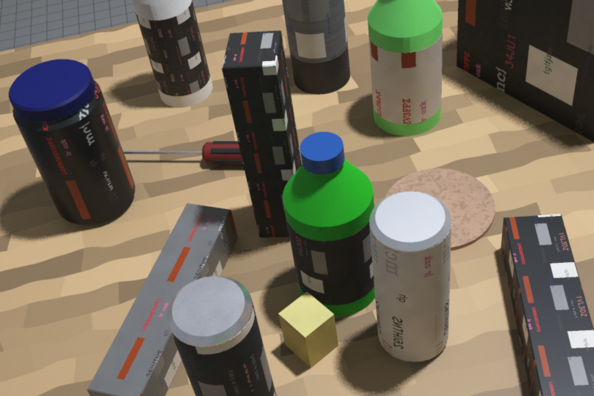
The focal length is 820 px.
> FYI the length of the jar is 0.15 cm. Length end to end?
It looks closer to 0.15 m, so I'd double-check that 0.15 cm.
